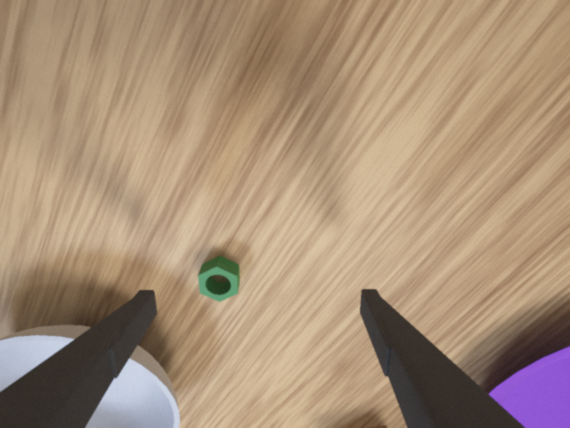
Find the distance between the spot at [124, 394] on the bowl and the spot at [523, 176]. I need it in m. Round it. 0.26
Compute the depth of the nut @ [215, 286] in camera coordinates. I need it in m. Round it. 0.17
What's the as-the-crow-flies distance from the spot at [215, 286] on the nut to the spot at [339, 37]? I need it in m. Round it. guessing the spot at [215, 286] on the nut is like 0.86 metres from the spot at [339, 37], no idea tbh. 0.13
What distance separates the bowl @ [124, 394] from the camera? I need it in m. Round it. 0.21
